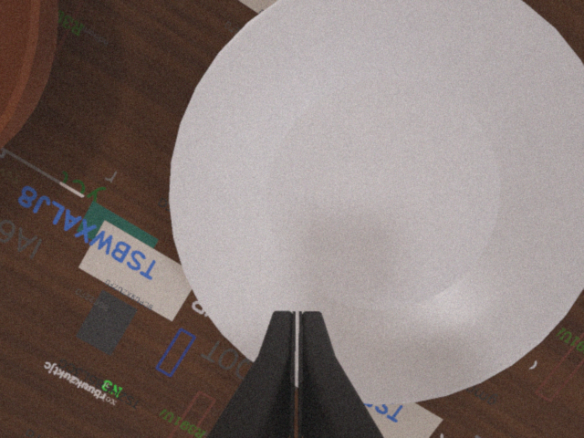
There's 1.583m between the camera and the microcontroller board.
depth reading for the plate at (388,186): 0.22m
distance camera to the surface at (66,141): 0.222m
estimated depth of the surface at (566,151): 0.205m
